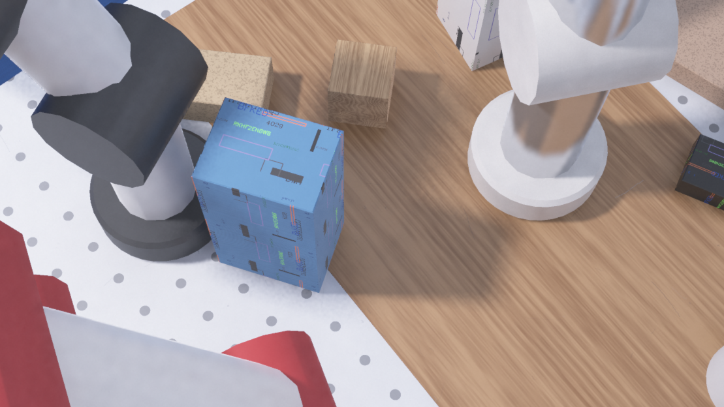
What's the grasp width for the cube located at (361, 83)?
The cube located at (361, 83): about 5.2 cm.

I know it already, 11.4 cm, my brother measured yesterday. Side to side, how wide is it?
11.4 cm wide.

